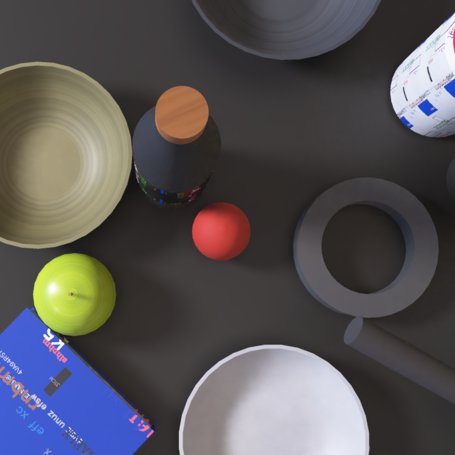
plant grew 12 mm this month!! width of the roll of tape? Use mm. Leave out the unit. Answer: 117
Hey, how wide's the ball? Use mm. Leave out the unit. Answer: 45
